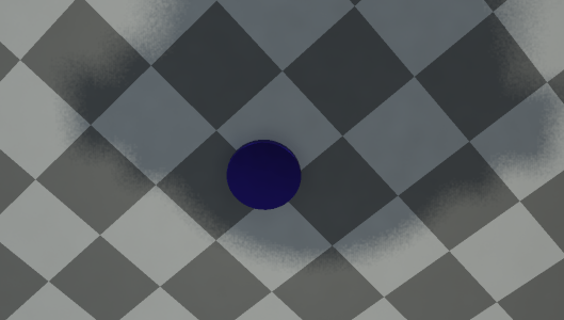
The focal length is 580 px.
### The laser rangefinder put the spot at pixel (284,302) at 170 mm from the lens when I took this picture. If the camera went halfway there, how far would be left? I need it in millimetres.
85 mm.

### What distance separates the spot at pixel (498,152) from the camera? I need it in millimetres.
152 mm.

